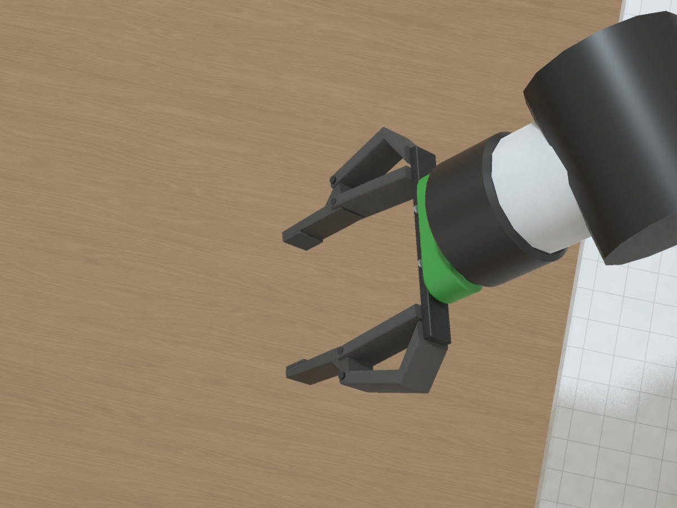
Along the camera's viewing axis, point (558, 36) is 185 cm out.
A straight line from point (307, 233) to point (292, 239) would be 1 cm long.
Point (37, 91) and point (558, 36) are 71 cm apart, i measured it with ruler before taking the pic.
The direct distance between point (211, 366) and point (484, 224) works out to 107 cm.
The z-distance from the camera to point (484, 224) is 70 cm.
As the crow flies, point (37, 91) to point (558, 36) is 71 cm.
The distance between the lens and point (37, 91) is 185 cm.
